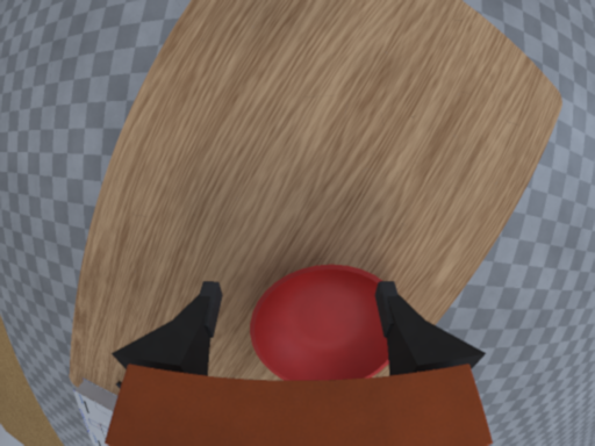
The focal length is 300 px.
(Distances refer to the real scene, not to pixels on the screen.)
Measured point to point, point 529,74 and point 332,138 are 160 millimeters apart.
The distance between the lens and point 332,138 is 171 millimeters.
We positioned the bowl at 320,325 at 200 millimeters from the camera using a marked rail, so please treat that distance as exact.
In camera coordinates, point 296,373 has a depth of 193 millimeters.
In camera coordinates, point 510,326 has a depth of 201 millimeters.
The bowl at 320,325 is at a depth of 200 millimeters.
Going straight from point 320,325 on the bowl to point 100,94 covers 235 millimeters.
